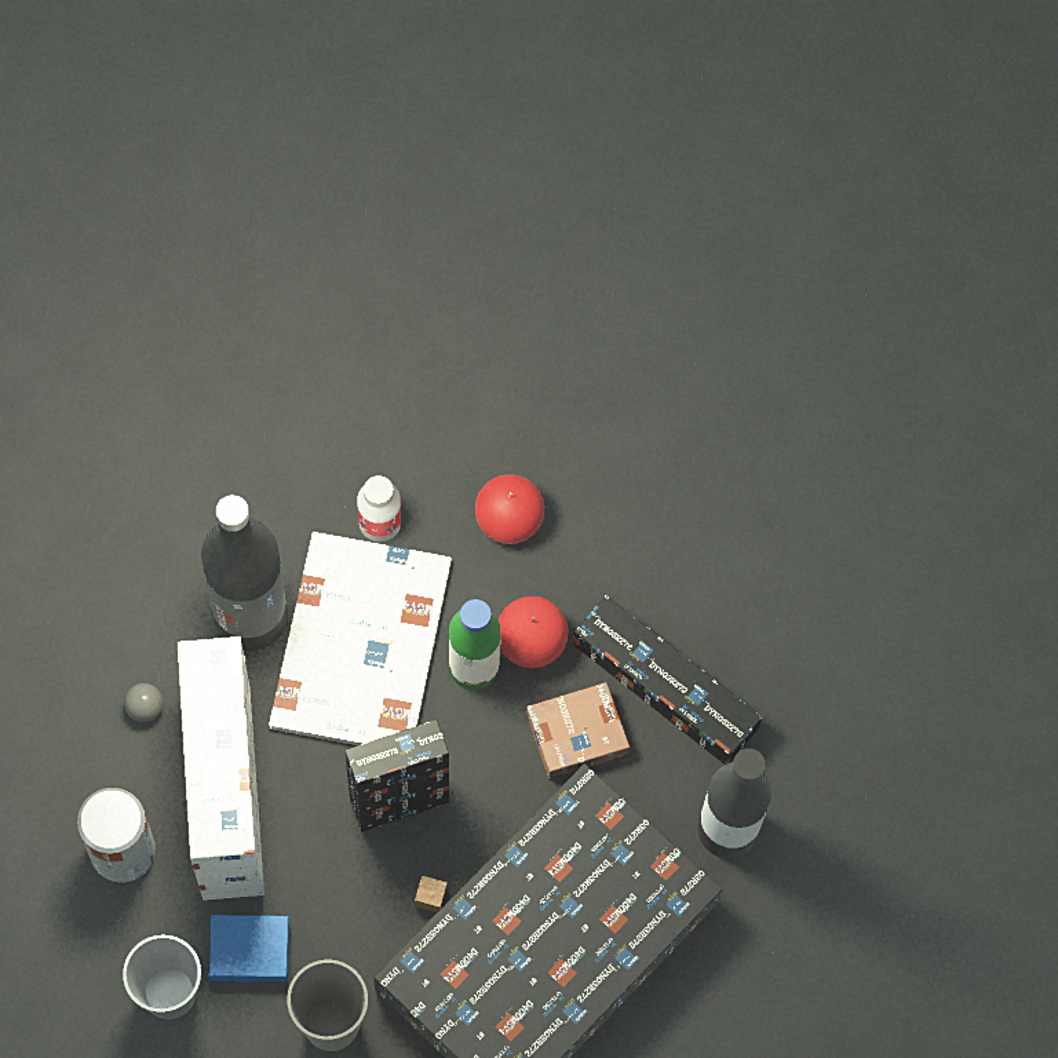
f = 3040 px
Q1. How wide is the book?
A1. I'd estimate 0.5 ft.

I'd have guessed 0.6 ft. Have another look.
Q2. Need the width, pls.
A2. The book: about 0.5 ft.

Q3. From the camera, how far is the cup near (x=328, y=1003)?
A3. The depth is 9.8 ft.

